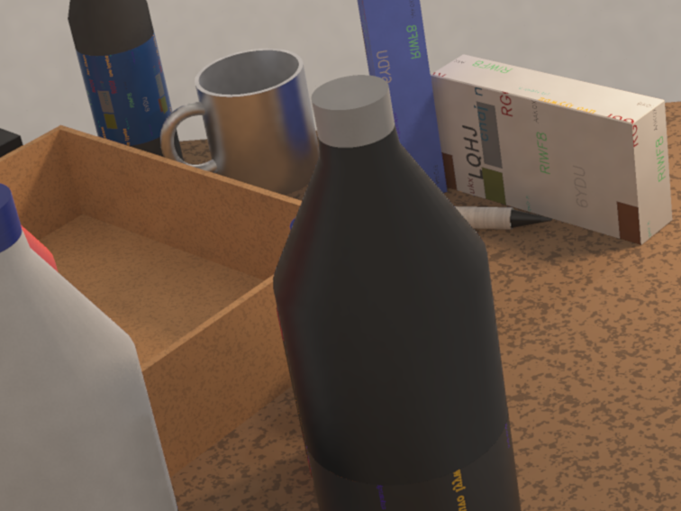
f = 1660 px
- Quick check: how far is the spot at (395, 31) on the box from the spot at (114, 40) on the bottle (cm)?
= 21.7
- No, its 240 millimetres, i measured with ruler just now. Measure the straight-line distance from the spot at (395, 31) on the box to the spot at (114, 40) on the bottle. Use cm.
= 24
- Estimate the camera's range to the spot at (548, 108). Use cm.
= 120.7
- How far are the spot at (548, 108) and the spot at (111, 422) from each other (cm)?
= 60.3
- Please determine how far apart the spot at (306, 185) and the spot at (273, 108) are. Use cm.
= 8
